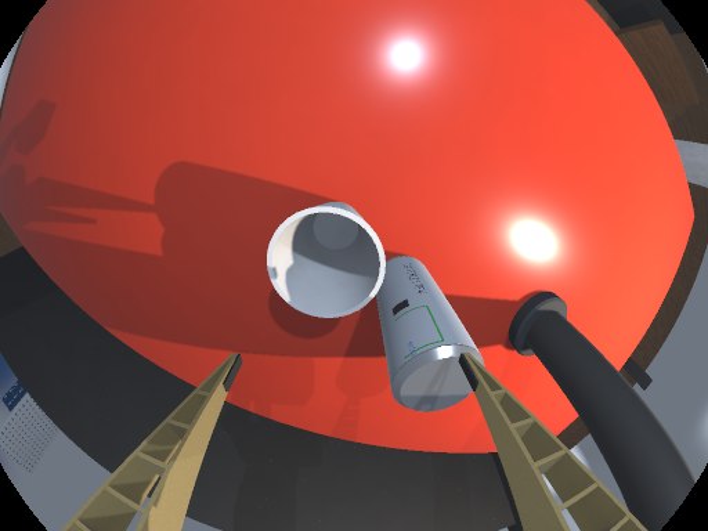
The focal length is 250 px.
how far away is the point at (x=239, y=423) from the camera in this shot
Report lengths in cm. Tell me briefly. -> About 45.2 cm.
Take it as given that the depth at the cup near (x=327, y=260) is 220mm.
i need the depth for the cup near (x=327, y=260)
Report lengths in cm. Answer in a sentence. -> It's 22 cm.
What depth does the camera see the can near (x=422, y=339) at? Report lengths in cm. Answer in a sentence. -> It's 13 cm away.
